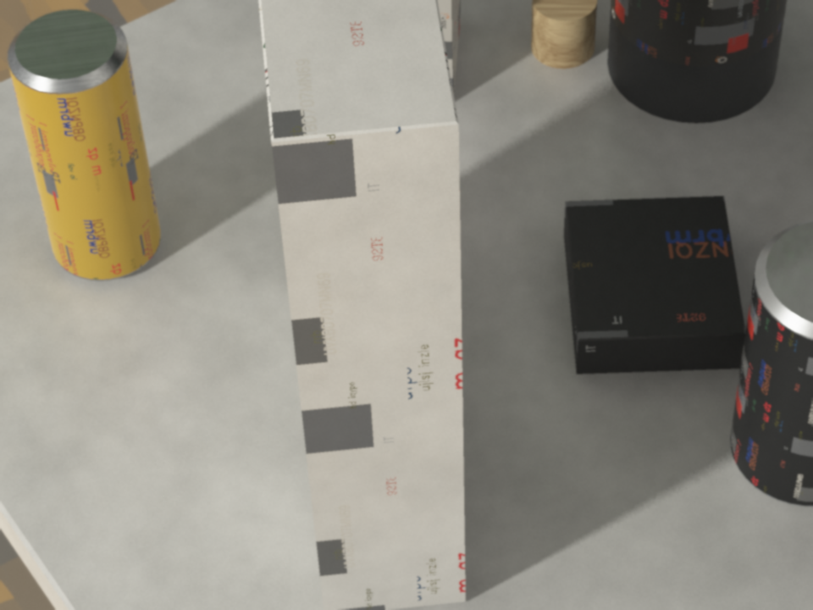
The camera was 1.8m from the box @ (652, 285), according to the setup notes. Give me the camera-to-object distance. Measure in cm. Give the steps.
Distance from the camera ≈ 180.0 cm (given)
There's nothing to calculate: the depth is 180.0 cm.
